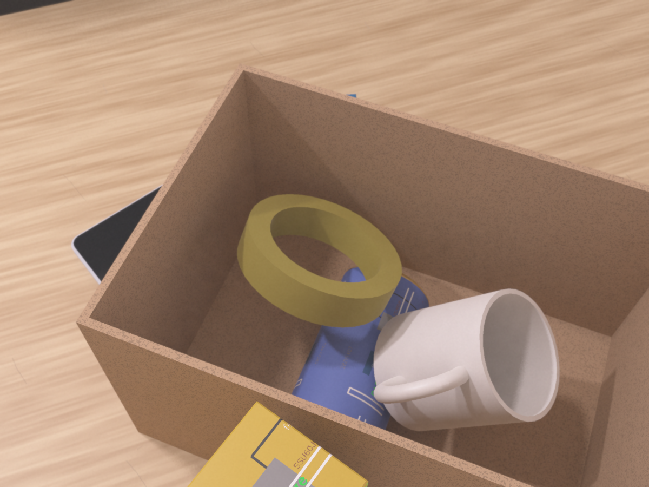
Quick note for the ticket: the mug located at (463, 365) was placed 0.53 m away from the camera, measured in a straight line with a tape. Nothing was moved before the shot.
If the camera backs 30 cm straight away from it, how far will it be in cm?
83 cm.
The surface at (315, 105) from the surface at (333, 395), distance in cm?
22.4 cm.
